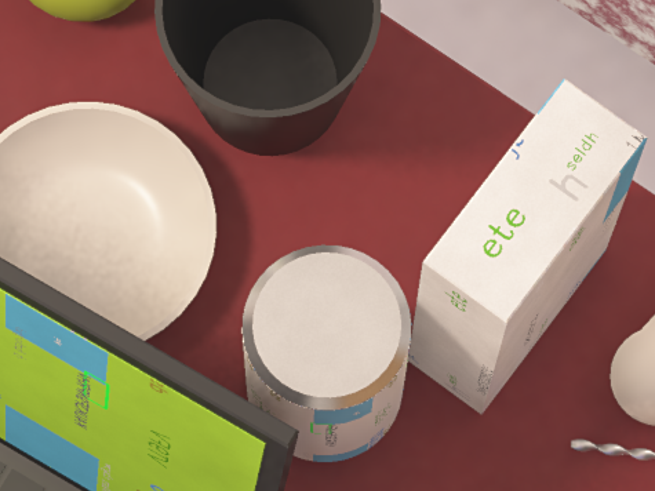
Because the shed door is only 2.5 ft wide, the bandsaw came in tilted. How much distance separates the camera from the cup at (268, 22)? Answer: 4.7 ft
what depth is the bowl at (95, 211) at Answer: 4.6 ft
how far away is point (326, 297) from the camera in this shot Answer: 4.2 ft
